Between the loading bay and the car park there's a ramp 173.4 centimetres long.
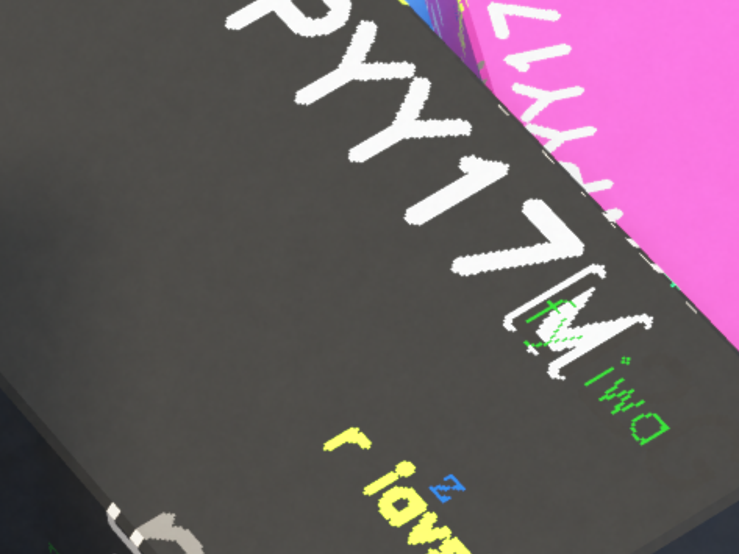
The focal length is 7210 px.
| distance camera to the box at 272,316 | 72.2 centimetres |
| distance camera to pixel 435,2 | 83.5 centimetres |
